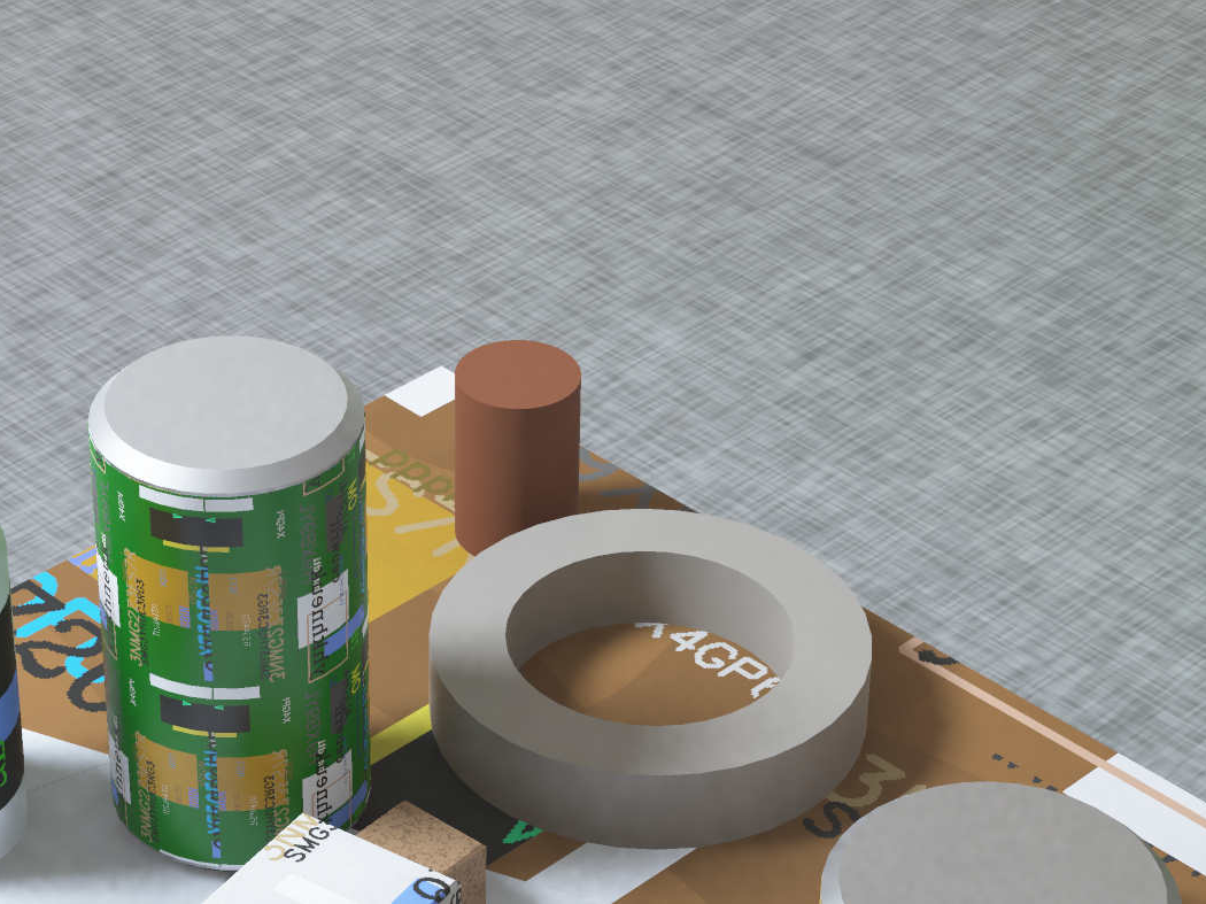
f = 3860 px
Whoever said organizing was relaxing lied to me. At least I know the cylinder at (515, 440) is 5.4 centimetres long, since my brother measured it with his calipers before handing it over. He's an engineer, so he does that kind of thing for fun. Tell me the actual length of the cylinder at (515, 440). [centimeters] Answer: 5.4 centimetres
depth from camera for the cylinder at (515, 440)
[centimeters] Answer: 107.4 centimetres
